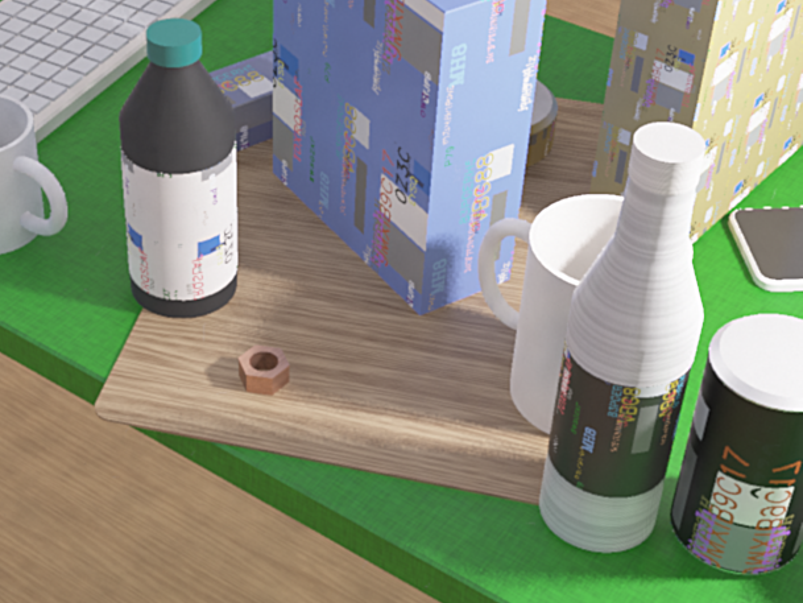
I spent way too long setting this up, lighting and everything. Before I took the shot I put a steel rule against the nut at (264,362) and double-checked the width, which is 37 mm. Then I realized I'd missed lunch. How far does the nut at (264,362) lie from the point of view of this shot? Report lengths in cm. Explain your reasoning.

Actual size = 3.7 cm (your figure)
Opposite edges: (239, 366), (287, 373)
Size in the image = √((287 - 239)² + (373 - 366)²) = 49 px
Focal length ≈ 1590 px
Distance = focal length × actual size / size in the image = 1590 × 3.7 / 49 = 120.1 cm
